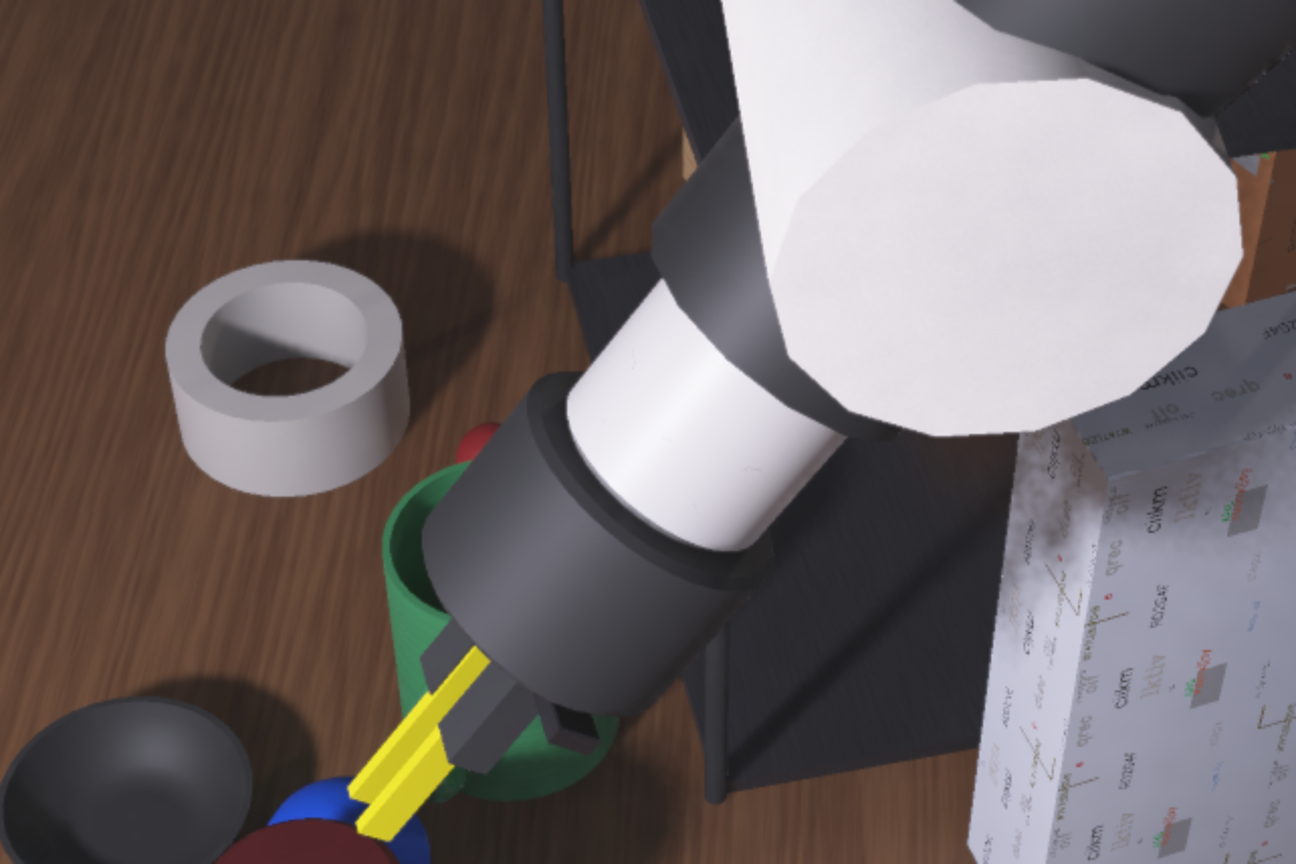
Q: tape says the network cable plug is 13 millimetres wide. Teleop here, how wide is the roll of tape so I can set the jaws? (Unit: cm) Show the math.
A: Distance ≈ 119.1 cm
Endpoints: (173, 395), (405, 361)
Size in the image = √((405 − 173)² + (395 − 361)²) = 234 px
Focal length ≈ 2660 px
Physical size = distance × size in the image ÷ focal length = 119.1 × 234 ÷ 2660 = 10.5 cm
